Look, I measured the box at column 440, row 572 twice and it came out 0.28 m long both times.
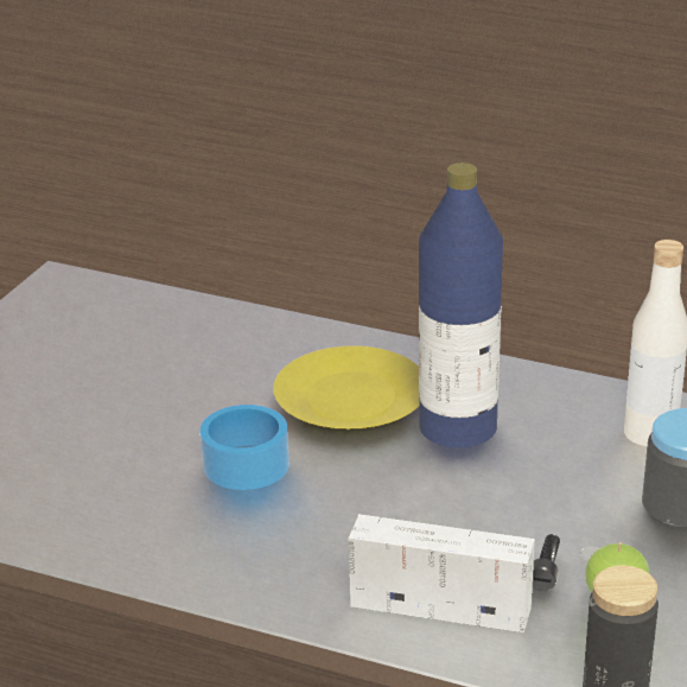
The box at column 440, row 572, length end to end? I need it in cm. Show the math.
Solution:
Actual size = 28.0 cm (from the question)
No estimate is needed, so the answer is 28.0 cm.
